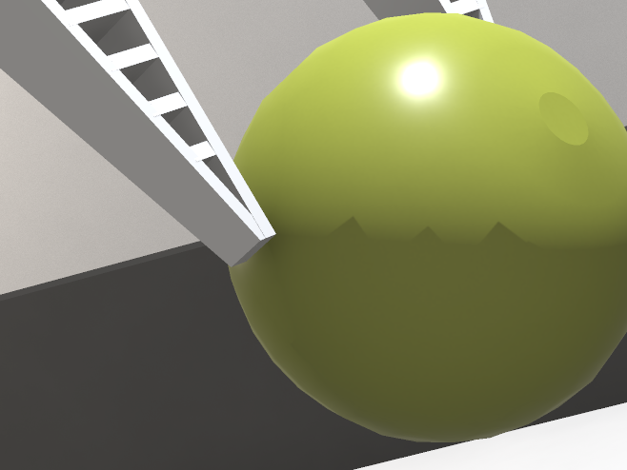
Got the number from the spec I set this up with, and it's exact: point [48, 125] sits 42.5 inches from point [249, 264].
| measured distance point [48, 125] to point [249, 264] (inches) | 42.5 |
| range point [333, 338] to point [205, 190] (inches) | 1.3 |
